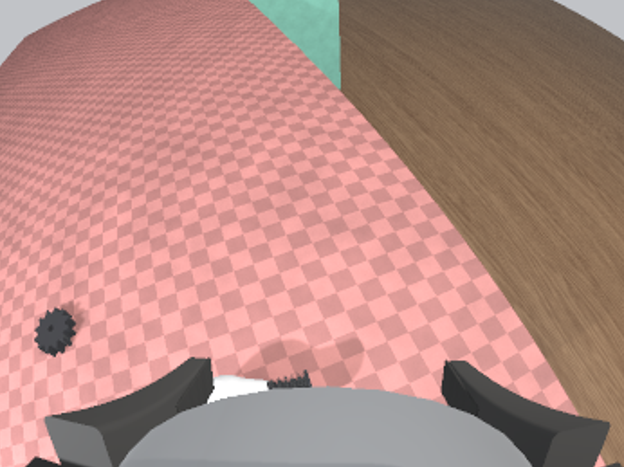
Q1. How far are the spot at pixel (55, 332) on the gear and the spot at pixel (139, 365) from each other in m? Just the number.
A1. 0.092

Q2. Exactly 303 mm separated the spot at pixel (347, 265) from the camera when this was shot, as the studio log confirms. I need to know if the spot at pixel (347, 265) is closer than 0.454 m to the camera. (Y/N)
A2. Y

